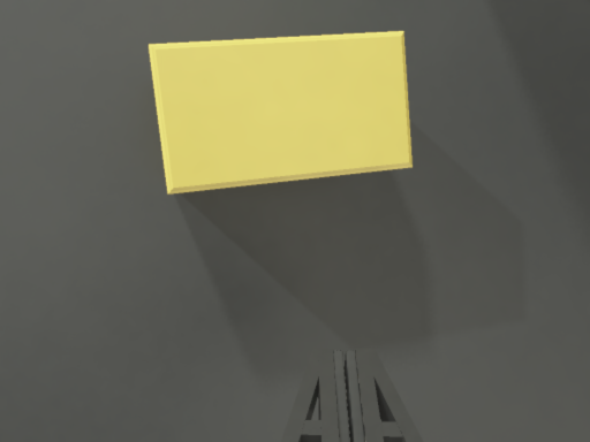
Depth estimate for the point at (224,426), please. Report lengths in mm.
about 161mm
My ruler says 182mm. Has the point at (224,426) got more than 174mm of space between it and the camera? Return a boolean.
true
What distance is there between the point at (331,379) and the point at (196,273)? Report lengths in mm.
about 74mm
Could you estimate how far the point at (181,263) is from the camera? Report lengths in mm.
about 172mm
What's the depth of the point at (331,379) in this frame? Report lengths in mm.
about 114mm
